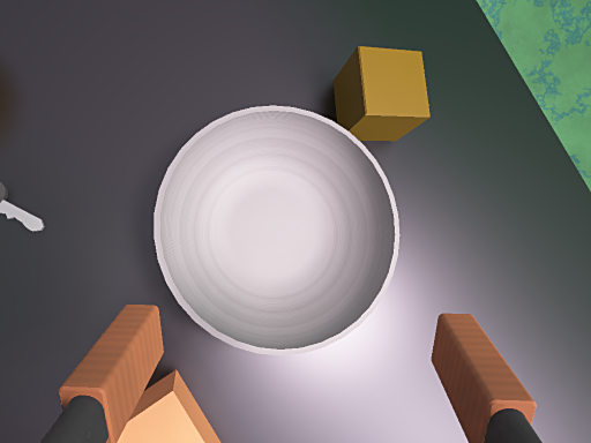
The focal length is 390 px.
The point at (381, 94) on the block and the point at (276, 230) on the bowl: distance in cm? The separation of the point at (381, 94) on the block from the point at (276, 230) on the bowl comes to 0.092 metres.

9.2 cm

